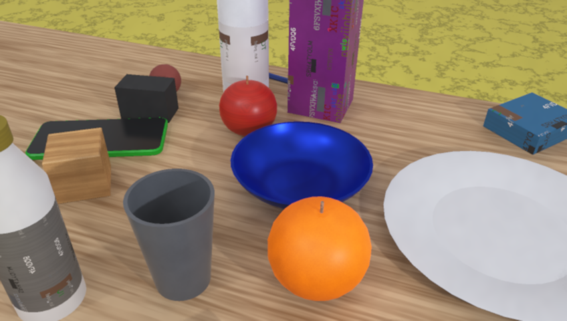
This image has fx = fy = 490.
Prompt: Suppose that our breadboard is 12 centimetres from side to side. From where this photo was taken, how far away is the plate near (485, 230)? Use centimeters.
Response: Relative to the camera, the plate near (485, 230) sits at a depth of 45.4 centimetres.

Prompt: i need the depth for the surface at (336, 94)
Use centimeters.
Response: Measured from the camera, the surface at (336, 94) is 58.9 centimetres away.

